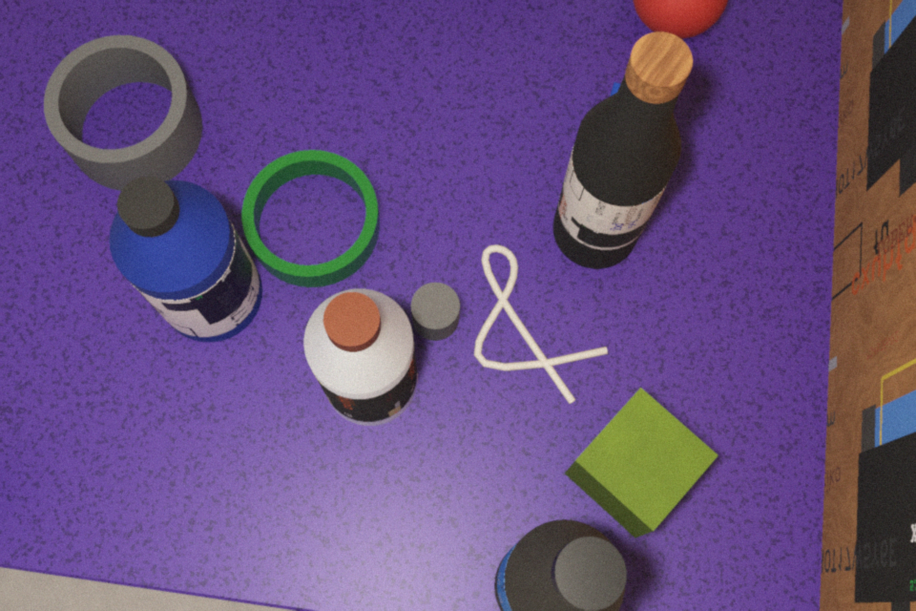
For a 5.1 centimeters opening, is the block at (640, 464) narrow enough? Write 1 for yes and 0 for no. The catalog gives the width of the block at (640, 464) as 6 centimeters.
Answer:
0.
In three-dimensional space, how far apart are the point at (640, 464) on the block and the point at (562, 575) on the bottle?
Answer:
19.4 centimeters.
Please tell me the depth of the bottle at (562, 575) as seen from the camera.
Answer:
43 centimeters.
